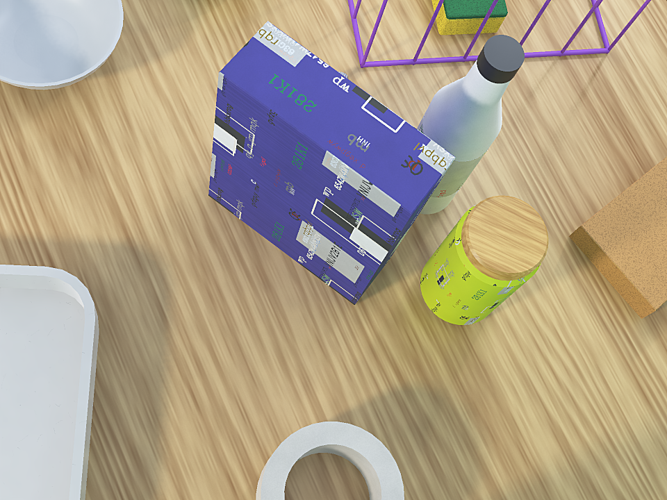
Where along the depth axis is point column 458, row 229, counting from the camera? 728 mm
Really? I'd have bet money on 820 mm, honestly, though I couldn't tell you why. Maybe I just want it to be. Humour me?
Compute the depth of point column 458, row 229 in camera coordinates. 728 mm
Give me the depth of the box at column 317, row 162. 646 mm
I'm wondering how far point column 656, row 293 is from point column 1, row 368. 571 mm
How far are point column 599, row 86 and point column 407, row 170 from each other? 397 mm
